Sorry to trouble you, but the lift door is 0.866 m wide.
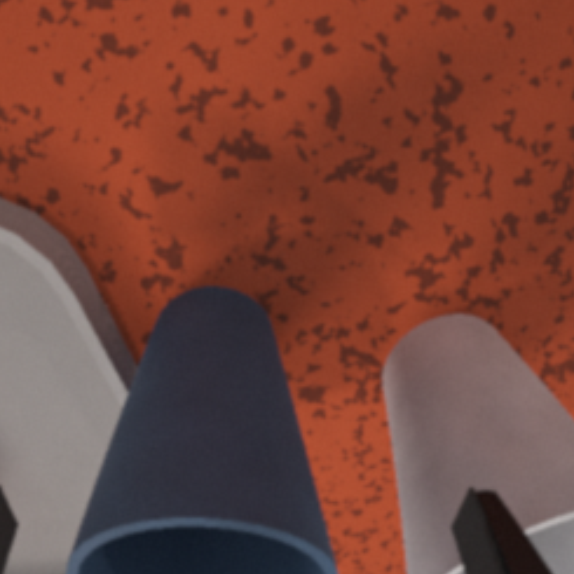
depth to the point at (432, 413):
0.173 m
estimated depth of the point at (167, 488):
0.106 m
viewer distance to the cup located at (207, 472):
0.111 m
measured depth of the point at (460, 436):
0.156 m
